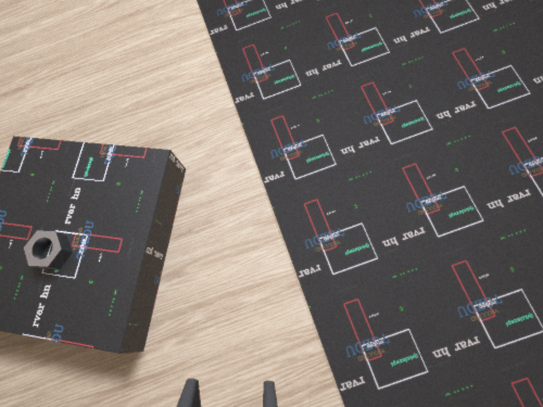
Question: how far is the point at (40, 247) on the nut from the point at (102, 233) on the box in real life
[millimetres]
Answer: 57 millimetres

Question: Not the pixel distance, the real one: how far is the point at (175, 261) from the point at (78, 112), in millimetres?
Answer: 228 millimetres

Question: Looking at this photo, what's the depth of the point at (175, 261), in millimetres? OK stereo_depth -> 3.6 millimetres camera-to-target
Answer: Roughly 388 millimetres. The 3.6 millimetres figure must have the wrong number or unit.

